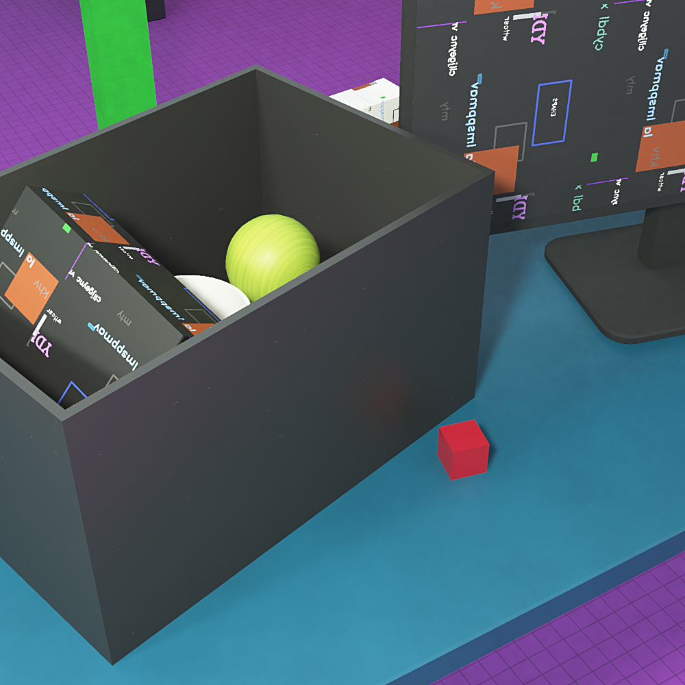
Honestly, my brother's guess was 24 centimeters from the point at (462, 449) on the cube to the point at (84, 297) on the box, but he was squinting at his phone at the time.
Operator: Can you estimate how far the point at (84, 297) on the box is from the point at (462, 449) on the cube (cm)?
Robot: about 32.1 centimeters
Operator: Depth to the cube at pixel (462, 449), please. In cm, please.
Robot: about 89.1 centimeters
